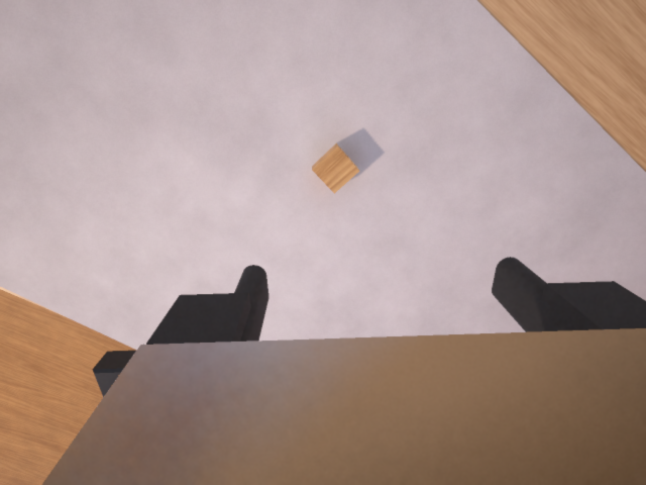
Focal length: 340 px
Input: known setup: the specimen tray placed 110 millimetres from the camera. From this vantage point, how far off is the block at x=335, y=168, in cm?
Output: ~25.3 centimeters.
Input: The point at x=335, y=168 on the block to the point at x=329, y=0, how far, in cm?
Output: ~10.9 centimeters.
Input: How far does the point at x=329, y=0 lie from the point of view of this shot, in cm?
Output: ~22.2 centimeters.
